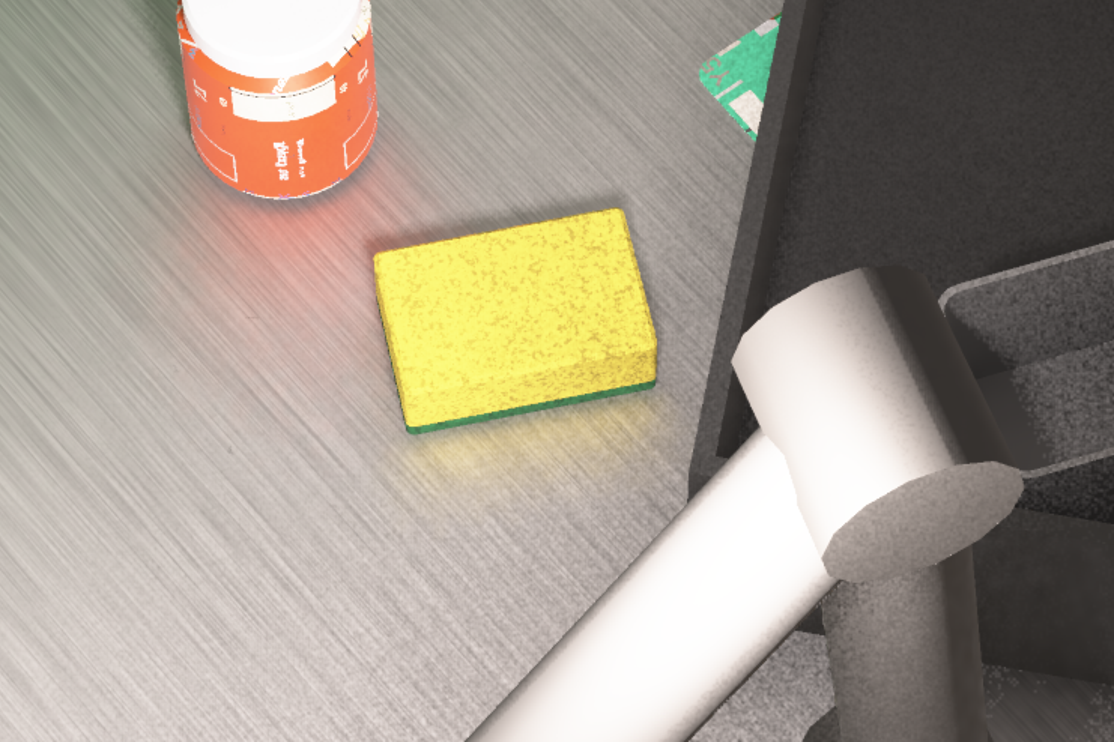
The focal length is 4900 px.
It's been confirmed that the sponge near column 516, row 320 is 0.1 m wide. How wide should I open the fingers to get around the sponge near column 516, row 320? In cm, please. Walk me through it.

Actual span = 10.0 cm (as stated)
So the width is 10.0 cm.
